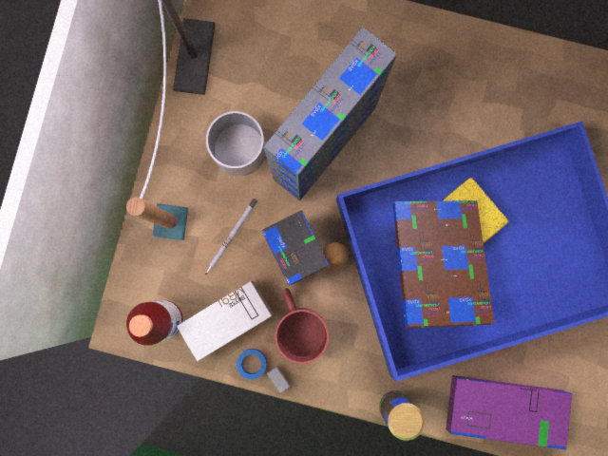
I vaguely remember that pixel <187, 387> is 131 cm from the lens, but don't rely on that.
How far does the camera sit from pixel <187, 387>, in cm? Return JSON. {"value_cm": 204.9}
